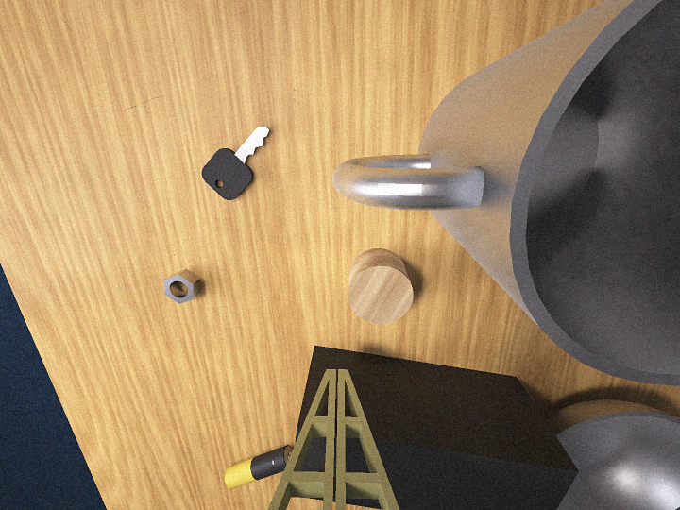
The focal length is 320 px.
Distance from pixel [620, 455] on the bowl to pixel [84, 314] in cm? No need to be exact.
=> 35 centimeters.
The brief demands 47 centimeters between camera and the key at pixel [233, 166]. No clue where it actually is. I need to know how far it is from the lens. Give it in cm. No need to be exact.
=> 16 centimeters.
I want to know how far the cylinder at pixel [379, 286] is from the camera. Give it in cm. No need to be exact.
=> 15 centimeters.
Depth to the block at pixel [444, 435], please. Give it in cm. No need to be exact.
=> 15 centimeters.
